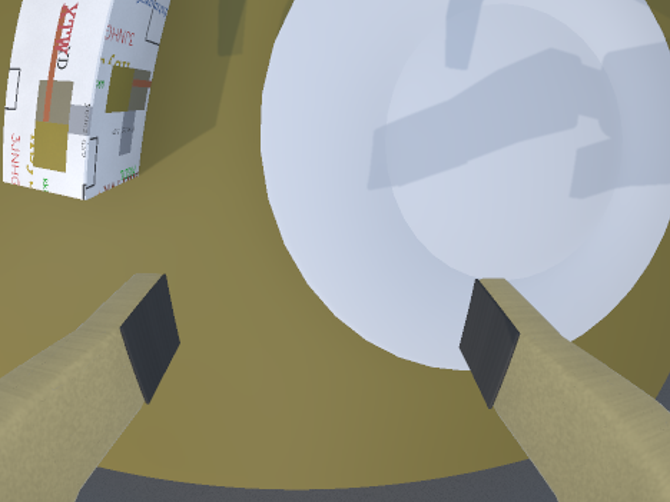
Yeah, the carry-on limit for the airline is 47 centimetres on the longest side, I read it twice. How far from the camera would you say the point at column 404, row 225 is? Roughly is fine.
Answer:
17 centimetres
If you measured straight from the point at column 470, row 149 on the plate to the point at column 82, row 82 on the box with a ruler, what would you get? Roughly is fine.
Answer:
16 centimetres
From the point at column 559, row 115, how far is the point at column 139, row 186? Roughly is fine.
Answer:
21 centimetres
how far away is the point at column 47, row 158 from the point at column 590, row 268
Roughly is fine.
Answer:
28 centimetres
